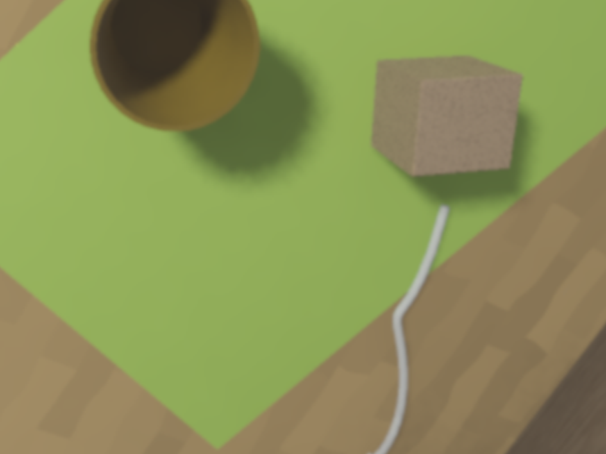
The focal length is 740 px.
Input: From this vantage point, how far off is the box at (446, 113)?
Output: 0.418 meters
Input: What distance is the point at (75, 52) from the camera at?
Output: 0.4 meters
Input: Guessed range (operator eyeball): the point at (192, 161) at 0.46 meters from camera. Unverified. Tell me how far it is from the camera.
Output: 0.447 meters
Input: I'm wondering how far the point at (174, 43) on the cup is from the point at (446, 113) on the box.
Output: 0.157 meters
